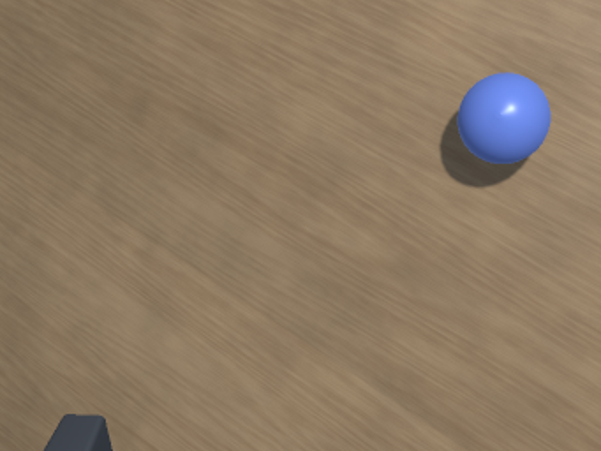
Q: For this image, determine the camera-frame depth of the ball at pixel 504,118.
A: ~37.6 cm
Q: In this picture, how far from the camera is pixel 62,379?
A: ~59.7 cm
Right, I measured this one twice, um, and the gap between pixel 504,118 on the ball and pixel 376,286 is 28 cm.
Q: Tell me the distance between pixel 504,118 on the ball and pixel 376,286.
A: 28 cm
